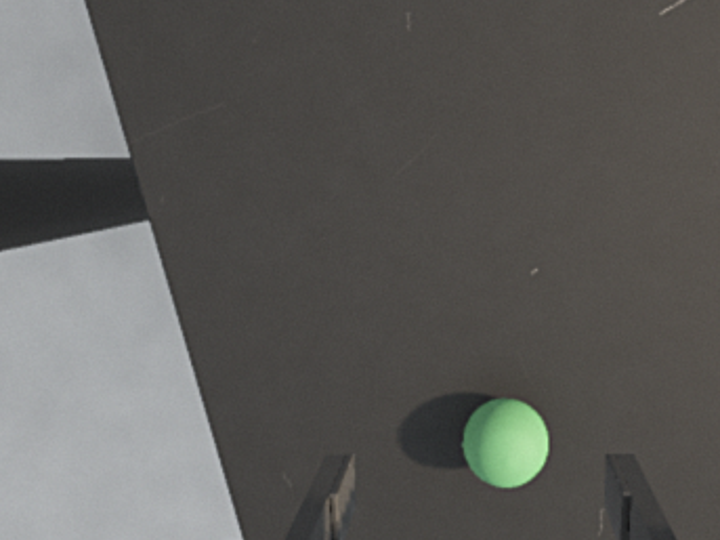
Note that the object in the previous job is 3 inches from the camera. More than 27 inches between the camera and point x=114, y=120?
yes
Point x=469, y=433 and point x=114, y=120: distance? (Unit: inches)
It comes to 36 inches.
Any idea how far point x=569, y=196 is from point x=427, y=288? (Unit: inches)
I get 3 inches.
